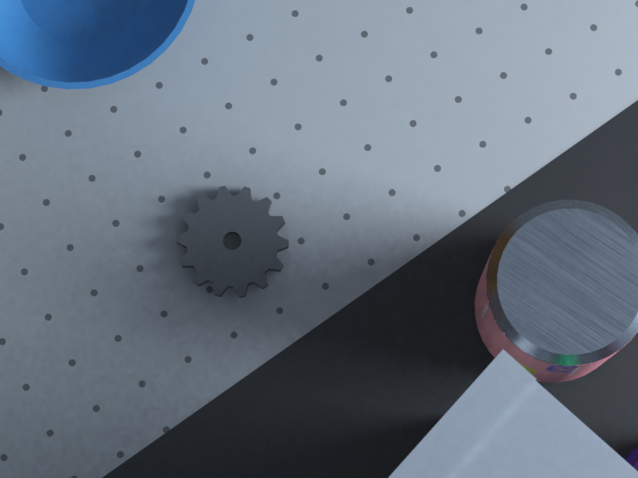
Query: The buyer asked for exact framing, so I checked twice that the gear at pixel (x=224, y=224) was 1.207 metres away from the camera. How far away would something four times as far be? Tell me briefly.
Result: It works out to 4.828 metres.
